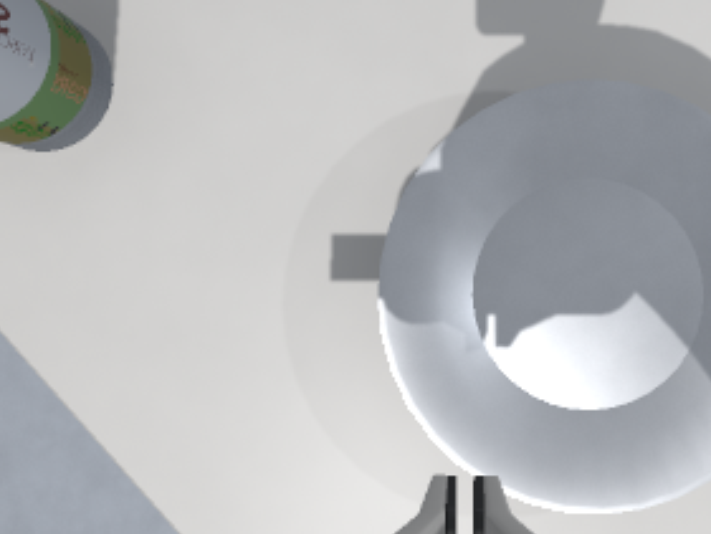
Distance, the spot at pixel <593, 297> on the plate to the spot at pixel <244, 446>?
15.5 cm

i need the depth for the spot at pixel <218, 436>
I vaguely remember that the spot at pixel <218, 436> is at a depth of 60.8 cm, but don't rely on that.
27.1 cm

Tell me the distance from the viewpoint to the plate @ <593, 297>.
24.1 cm

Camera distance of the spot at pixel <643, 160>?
23.4 cm

